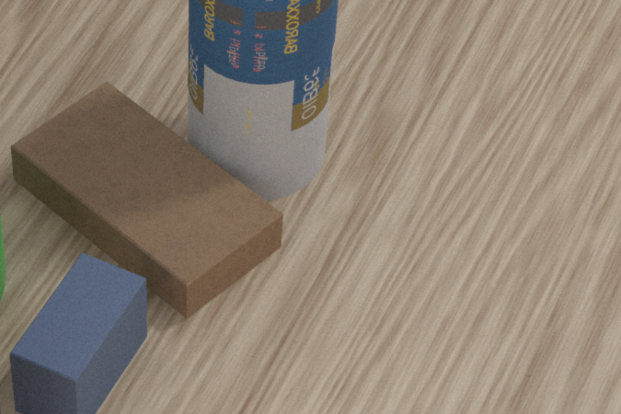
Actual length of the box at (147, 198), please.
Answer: 10.9 cm
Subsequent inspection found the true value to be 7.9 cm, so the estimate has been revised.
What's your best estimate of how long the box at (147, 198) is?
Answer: 7.9 cm
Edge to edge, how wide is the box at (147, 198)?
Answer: 4.3 cm
